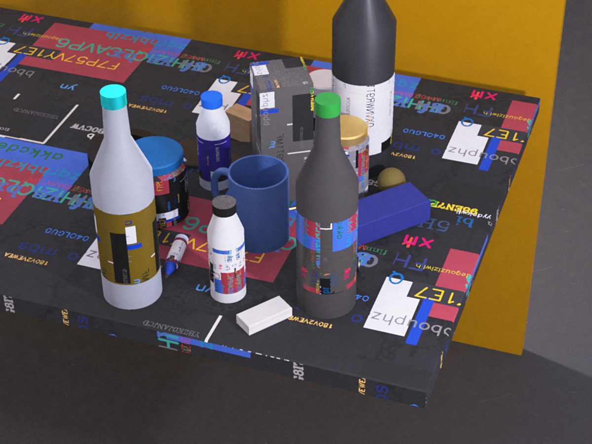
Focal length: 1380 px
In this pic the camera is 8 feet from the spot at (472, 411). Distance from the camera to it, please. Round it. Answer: From what you told me, 8 feet.
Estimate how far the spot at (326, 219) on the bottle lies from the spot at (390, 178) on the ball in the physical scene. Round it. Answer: Straight line: 1 foot.
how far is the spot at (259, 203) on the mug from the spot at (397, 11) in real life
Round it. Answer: Straight line: 2 feet.
